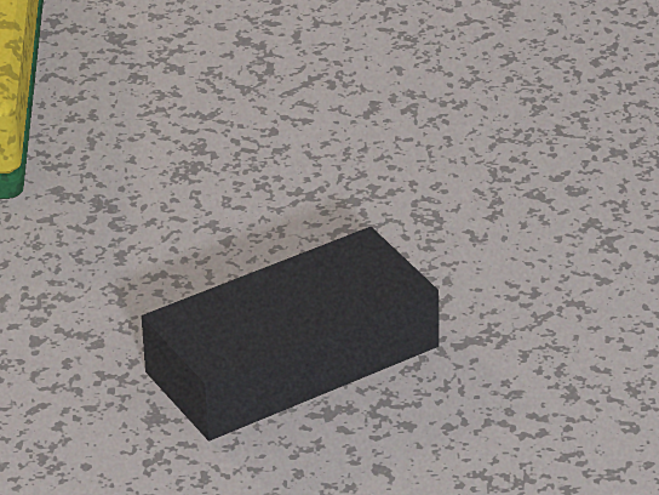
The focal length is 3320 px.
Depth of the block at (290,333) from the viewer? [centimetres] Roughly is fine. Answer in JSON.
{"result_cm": 66}
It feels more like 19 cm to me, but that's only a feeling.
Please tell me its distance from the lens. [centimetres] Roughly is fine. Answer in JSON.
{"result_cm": 66}
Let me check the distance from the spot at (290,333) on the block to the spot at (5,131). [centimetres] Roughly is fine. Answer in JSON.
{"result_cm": 9}
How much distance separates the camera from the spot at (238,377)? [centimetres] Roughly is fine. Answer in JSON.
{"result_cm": 65}
